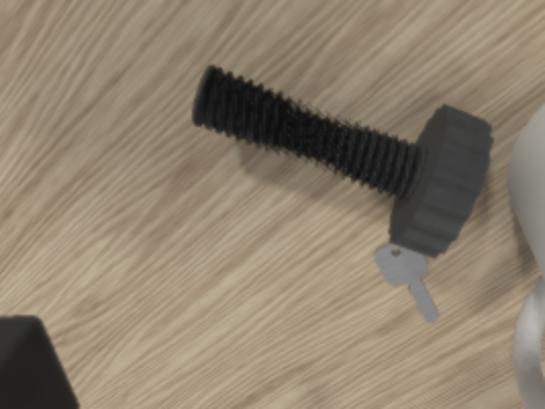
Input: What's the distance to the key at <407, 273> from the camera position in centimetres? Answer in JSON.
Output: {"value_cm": 20.8}
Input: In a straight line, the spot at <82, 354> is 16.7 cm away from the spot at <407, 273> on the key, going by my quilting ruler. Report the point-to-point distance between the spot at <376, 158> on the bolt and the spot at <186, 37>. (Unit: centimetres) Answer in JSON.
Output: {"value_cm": 7.7}
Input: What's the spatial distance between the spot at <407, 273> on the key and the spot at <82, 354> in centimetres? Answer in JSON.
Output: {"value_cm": 16.7}
